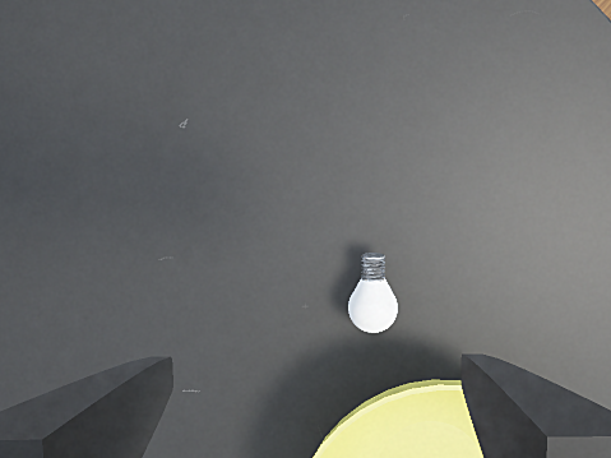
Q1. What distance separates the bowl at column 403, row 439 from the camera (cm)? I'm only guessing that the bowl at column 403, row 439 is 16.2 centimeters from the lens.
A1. 33.5 centimetres

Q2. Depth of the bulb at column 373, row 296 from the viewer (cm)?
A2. 29.8 centimetres

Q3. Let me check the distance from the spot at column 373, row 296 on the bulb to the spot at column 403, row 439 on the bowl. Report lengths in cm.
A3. 10.3 centimetres

